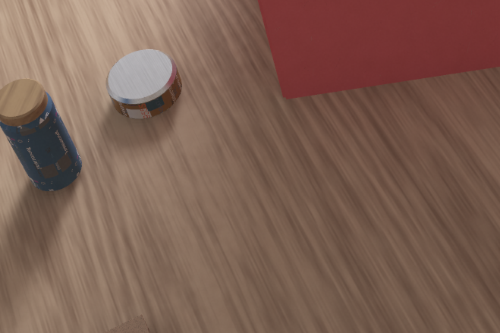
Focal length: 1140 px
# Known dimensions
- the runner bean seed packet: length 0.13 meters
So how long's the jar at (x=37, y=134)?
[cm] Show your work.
Depth ~ 124.1 cm
Edge pixels: (10, 82), (63, 187)
Size in the image = sqrt((63 - 10)**2 + (187 - 82)**2) = 118 px
Physical size = depth * size in the image / focal length = 124.1 * 118 / 1140 = 12.8 cm
